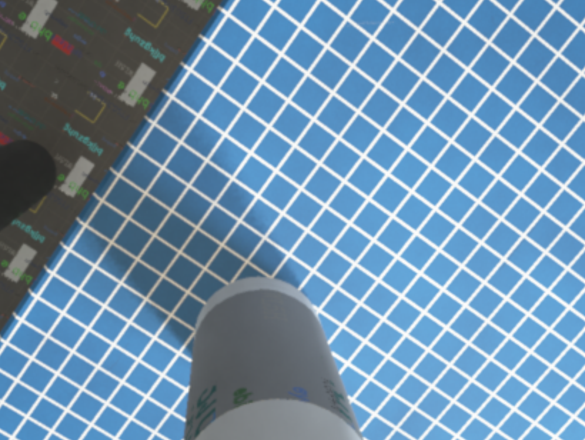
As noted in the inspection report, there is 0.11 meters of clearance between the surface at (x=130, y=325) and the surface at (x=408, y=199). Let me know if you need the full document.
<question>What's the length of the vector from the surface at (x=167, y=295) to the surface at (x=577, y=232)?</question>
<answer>about 0.15 meters</answer>
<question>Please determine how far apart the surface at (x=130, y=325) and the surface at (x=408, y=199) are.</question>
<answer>0.11 meters</answer>
